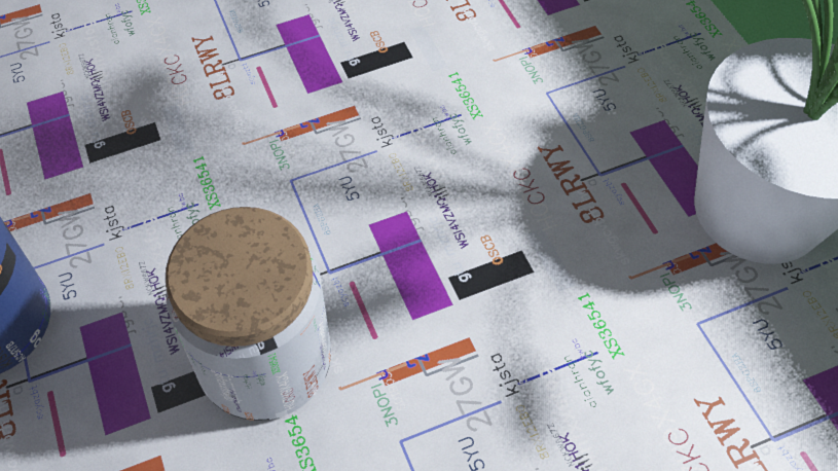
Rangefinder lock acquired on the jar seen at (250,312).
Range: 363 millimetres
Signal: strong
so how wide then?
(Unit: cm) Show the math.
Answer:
Depth = 36.3 cm (your figure)
Edge pixels: (182, 344), (320, 281)
Size in pixels = √((320 - 182)² + (344 - 281)²) = 152 px
Focal length ≈ 970 px
True size = depth · size in pixels / focal length = 36.3 · 152 / 970 = 5.7 cm
